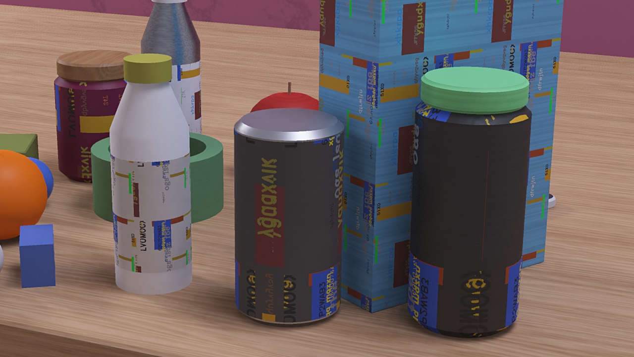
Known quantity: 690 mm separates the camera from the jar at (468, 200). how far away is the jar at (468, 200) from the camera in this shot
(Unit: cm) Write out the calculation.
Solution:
Distance from the camera ~ 69.0 cm (given)
So the depth is 69.0 cm.
